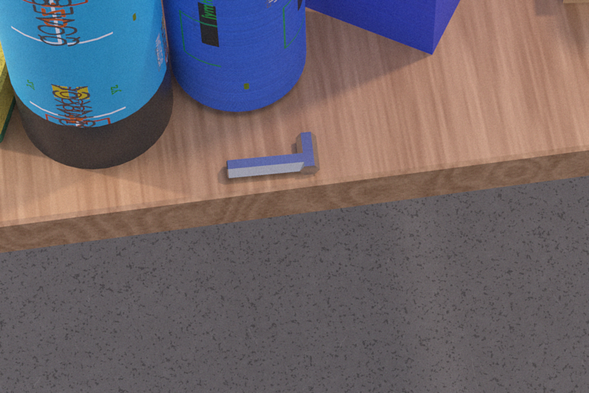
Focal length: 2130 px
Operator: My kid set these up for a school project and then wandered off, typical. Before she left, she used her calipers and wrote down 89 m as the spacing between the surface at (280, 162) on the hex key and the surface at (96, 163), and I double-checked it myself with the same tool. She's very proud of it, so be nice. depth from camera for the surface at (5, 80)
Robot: Maybe 1021mm.
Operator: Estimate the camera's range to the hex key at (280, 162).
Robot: Its depth is about 1019mm.
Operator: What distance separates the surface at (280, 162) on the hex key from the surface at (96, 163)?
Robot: I think there's been a mix-up: it looks like 89mm, not 89 m.
